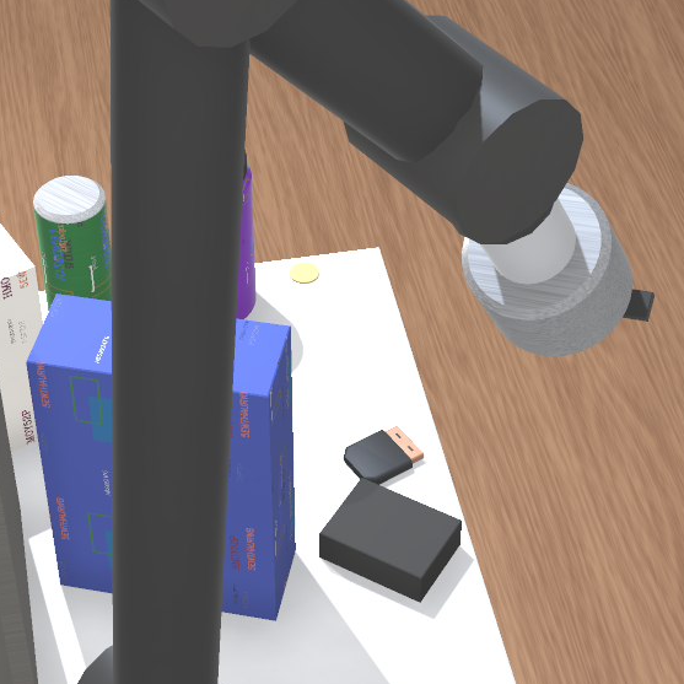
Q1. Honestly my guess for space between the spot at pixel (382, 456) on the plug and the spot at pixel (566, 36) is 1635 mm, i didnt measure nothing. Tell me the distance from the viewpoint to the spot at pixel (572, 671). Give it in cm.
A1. 215.3 cm.

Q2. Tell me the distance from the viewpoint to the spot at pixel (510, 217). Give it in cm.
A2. 90.9 cm.

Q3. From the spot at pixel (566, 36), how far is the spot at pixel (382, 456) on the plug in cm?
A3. 168.6 cm.

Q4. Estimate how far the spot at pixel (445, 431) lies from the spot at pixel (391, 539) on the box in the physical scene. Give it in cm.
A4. 106.7 cm.

